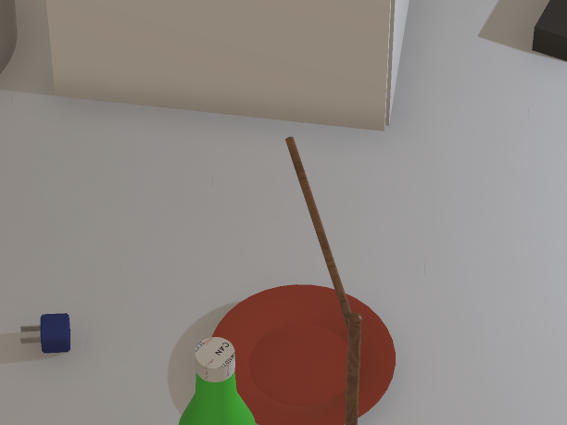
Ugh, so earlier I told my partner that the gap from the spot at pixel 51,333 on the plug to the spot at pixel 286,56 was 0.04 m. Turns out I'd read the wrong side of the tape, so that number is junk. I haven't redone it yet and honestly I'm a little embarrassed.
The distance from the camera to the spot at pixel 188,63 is 2.31 m.
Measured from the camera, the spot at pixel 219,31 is 2.27 m away.
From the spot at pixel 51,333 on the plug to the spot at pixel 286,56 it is 0.35 m.
